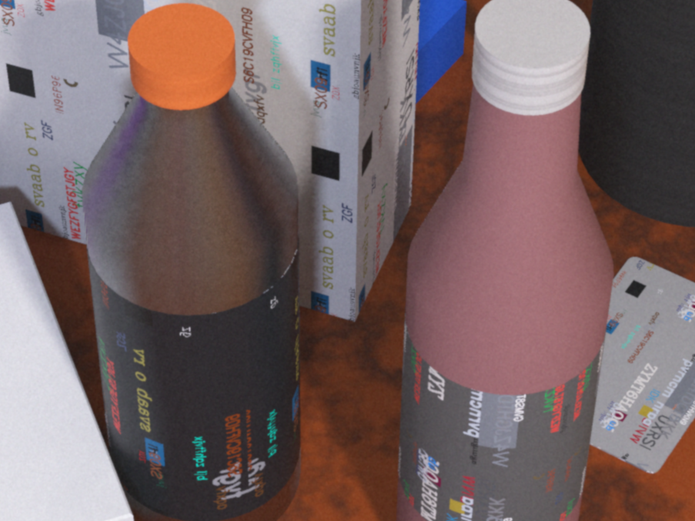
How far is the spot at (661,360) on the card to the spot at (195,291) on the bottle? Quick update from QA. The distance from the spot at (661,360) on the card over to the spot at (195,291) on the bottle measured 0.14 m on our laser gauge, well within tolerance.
0.14 m
